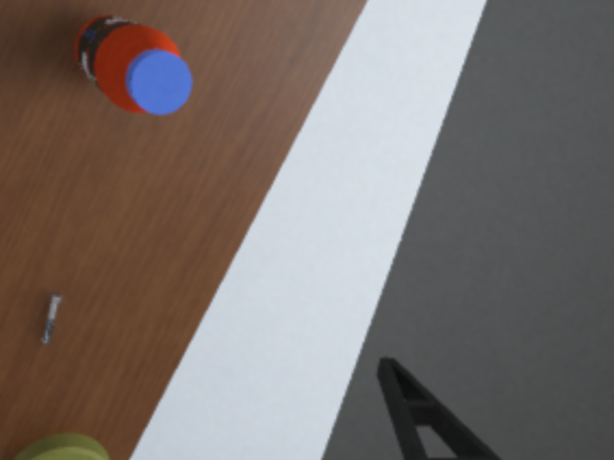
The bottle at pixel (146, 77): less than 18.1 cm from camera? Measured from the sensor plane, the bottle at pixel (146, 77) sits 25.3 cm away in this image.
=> nope
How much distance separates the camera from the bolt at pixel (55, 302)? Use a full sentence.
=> The bolt at pixel (55, 302) has a depth from the camera of 40.5 cm.
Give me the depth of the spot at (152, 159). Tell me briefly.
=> The camera depth at the spot at (152, 159) is 40.8 cm.
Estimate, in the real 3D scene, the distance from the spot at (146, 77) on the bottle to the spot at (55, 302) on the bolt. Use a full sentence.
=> The segment joining the spot at (146, 77) on the bottle and the spot at (55, 302) on the bolt has a length of 21.9 cm.
